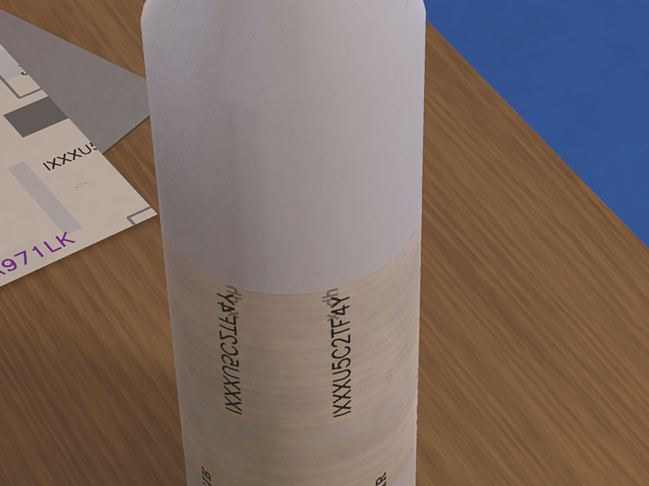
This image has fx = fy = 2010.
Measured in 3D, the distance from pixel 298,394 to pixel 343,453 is 3.7 centimeters.
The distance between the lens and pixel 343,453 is 70 centimeters.
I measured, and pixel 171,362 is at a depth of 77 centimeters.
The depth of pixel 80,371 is 76.7 centimeters.
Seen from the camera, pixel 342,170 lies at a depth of 56.4 centimeters.
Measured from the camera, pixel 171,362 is 77 centimeters away.
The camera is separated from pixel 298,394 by 62.4 centimeters.
